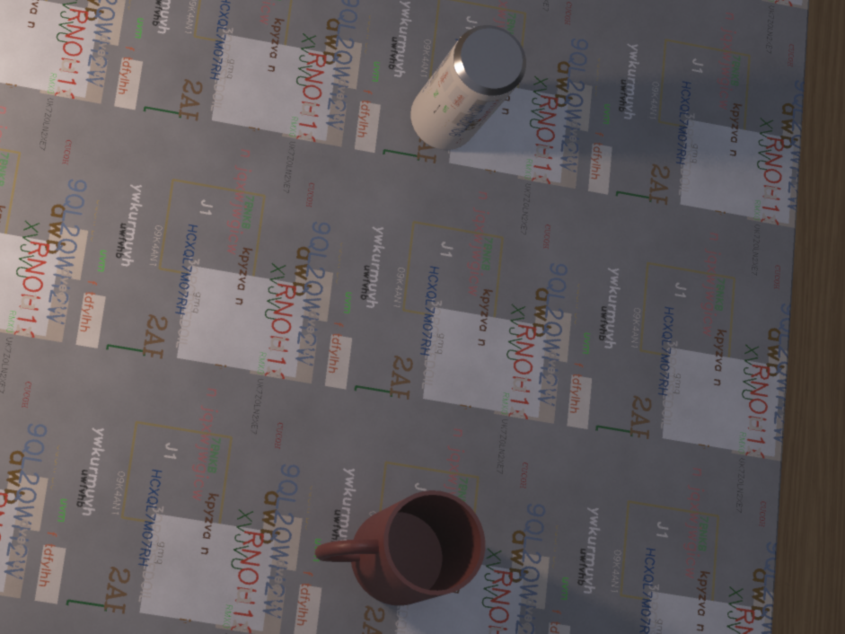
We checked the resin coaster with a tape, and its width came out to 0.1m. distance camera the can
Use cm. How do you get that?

Real size: about 5.0 cm
Opposite edges: (441, 64), (494, 110)
Apparent size = sqrt((494 - 441)^2 + (110 - 64)^2) = 70 px
Focal length: about 1850 px
Distance from the camera = focal length * real size / apparent size = 1850 * 5.0 / 70 = 132.1 cm
